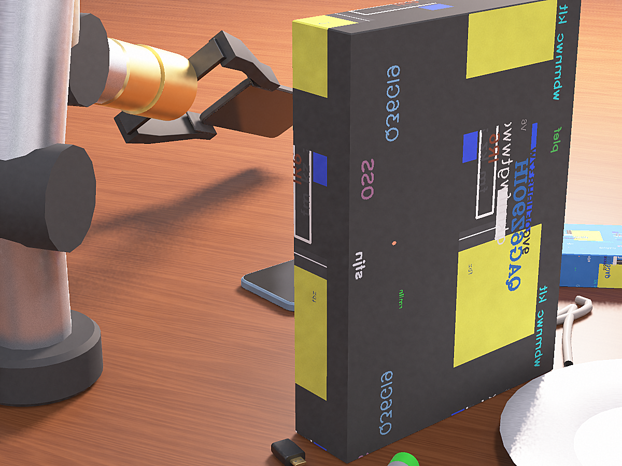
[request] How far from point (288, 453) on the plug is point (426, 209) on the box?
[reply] Roughly 172mm.
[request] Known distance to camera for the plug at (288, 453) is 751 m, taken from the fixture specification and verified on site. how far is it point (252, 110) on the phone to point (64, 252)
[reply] The distance is about 437mm.
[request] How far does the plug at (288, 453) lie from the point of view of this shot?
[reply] I think there's been a mix-up: it looks like 751mm, not 751 m.
